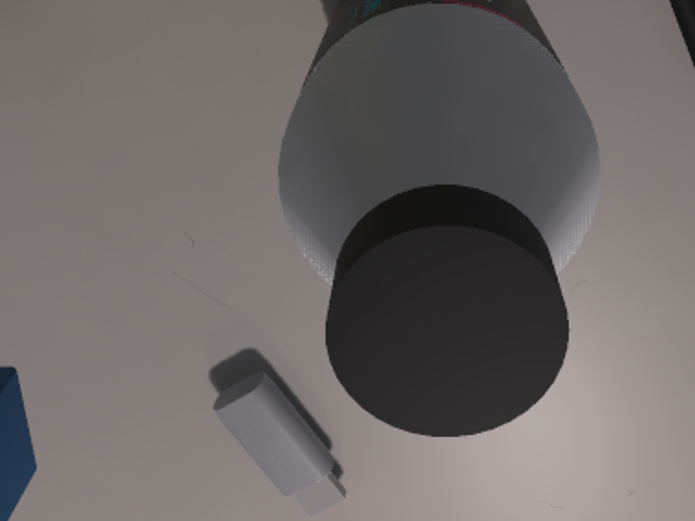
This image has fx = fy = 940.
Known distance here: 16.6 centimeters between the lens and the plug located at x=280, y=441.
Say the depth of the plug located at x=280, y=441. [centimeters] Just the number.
16.6
